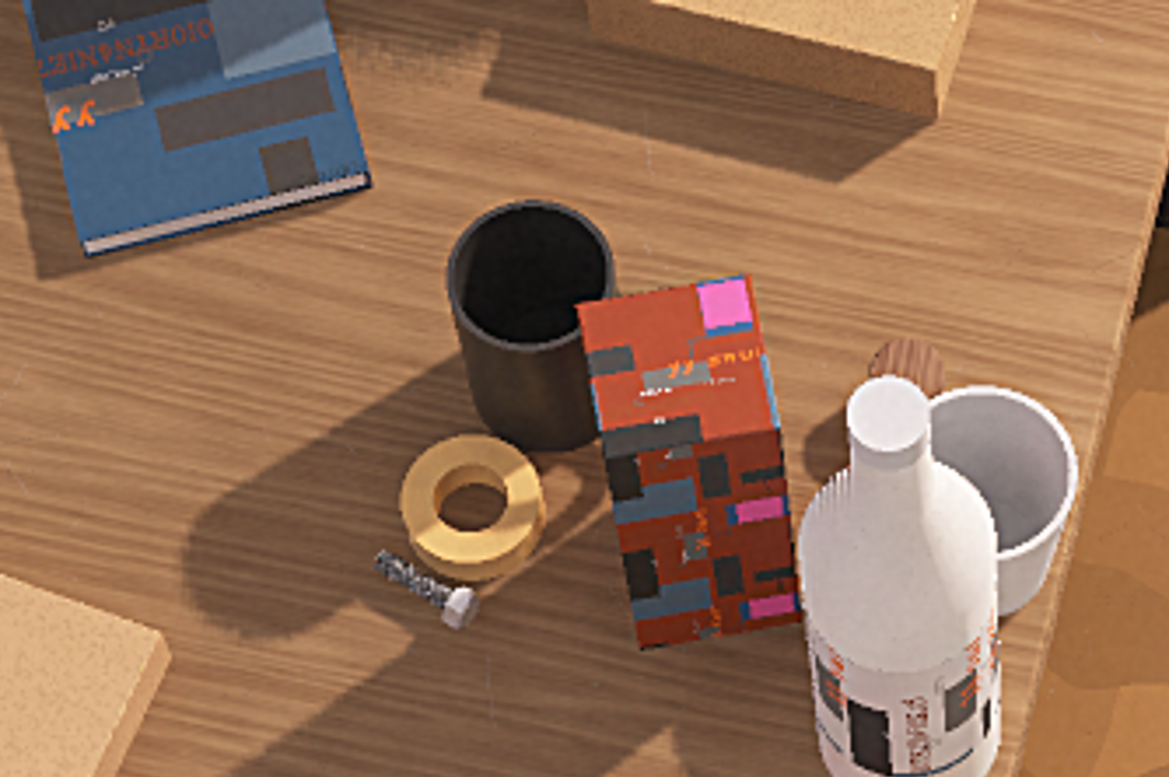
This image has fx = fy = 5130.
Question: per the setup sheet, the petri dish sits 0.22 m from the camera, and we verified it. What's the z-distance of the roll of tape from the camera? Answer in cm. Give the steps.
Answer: True size ≈ 5.7 cm
Endpoints: (408, 523), (541, 490)
Apparent size = √((541 - 408)² + (523 - 490)²) = 137 px
Distance = focal length × true size / apparent size = 5130 × 5.7 / 137 = 213.4 cm
